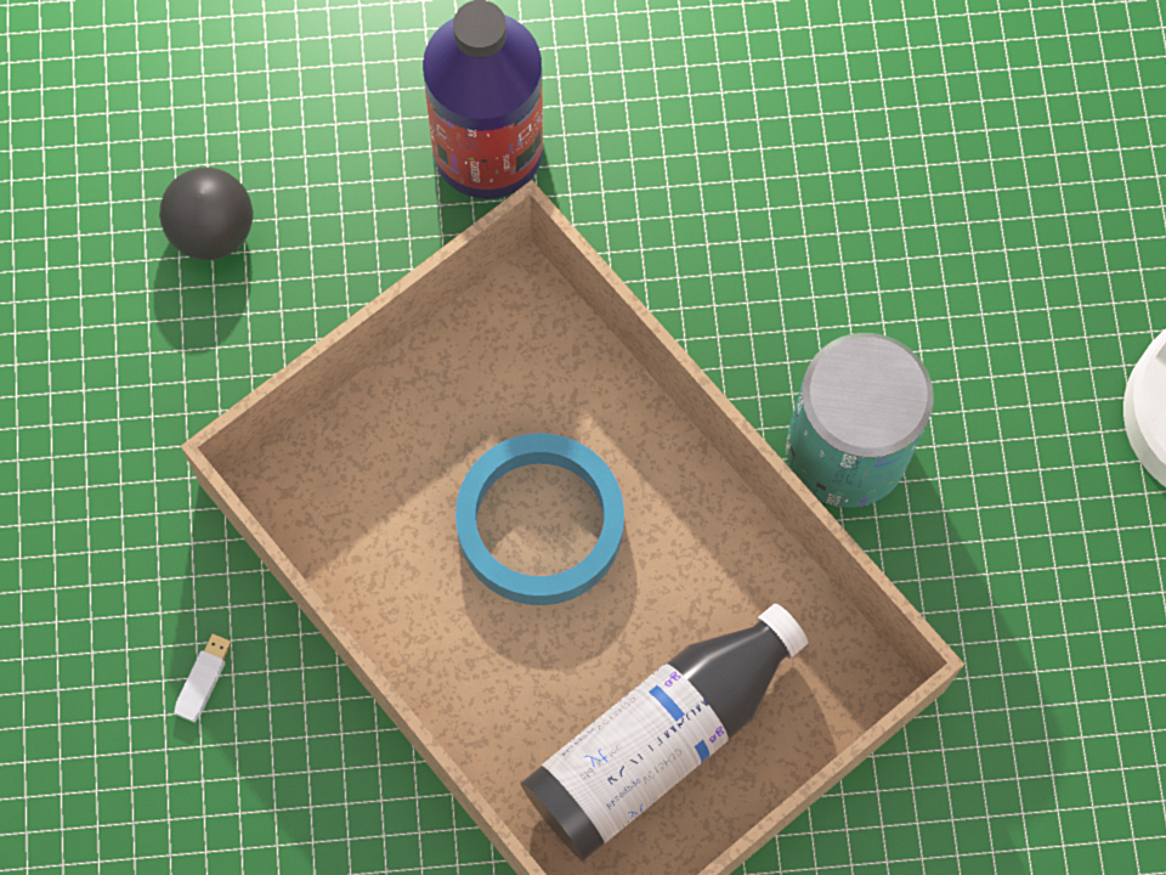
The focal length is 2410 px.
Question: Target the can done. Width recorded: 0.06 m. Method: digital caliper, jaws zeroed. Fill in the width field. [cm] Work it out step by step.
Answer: Physical size = 6.0 cm, as given
There's nothing to calculate: the width is 6.0 cm.
